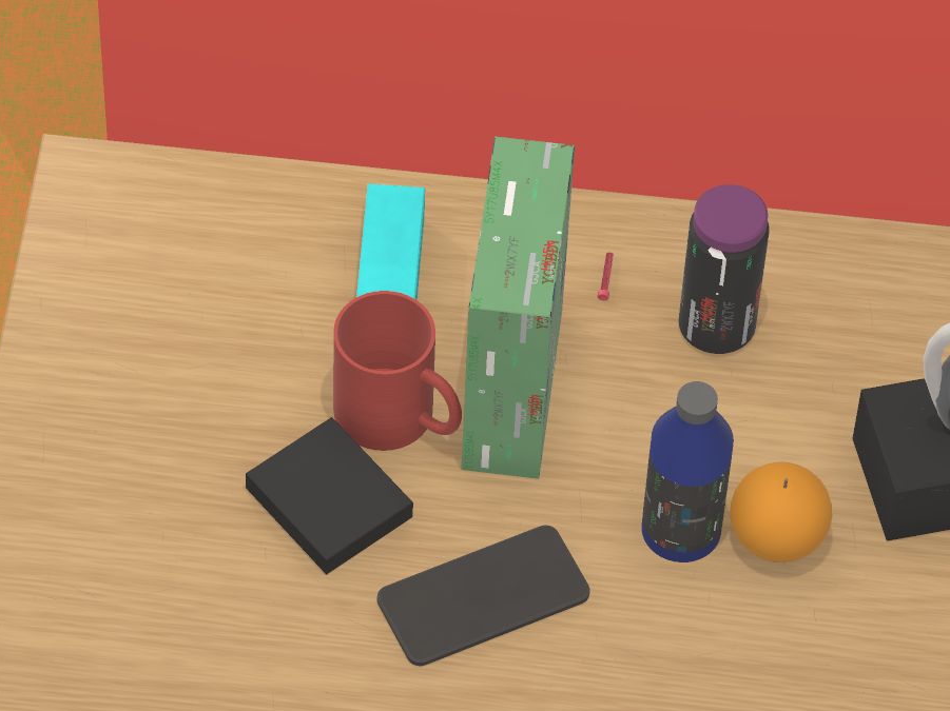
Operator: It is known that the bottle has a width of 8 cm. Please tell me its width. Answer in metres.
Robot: 0.08 meters
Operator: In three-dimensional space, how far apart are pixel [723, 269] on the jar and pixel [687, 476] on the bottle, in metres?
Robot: 0.25 meters
